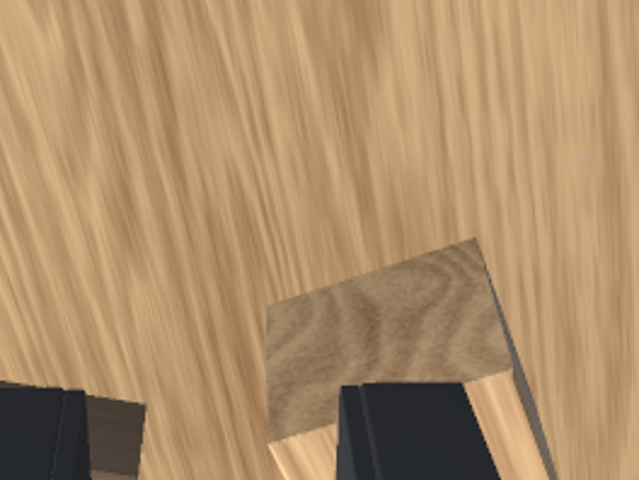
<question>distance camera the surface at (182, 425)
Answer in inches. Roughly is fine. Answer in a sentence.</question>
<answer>The depth is 11 inches.</answer>
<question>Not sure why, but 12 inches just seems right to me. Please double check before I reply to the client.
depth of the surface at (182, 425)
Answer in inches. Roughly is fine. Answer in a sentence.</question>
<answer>That's 11 inches.</answer>
